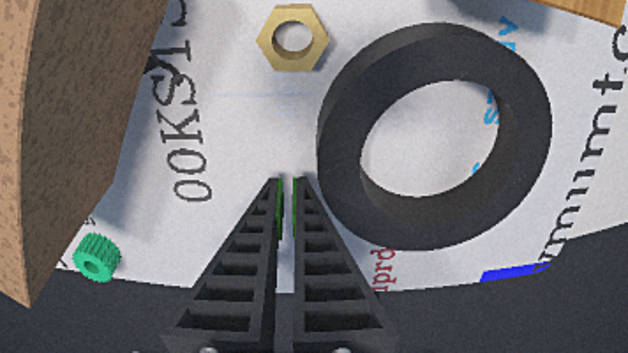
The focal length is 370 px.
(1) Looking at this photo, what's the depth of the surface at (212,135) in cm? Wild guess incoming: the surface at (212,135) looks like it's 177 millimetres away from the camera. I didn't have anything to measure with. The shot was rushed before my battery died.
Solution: ~17.9 cm.
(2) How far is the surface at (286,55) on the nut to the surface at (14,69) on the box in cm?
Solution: ~10.6 cm.
